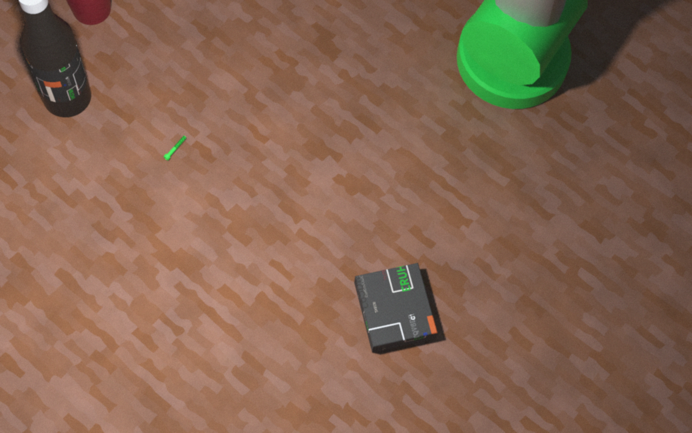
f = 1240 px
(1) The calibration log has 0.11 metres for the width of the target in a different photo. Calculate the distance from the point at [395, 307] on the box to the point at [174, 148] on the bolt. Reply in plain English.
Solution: Approximately 0.34 metres.
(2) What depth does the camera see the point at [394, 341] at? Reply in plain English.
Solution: The depth is 1.41 metres.
